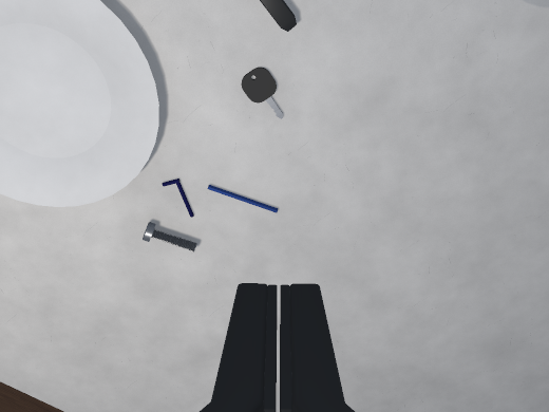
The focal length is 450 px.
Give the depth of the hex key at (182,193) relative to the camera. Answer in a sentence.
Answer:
The distance between the lens and the hex key at (182,193) is 42.8 cm.
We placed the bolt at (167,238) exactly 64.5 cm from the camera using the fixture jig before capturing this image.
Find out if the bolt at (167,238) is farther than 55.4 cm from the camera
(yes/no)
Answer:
Yes.
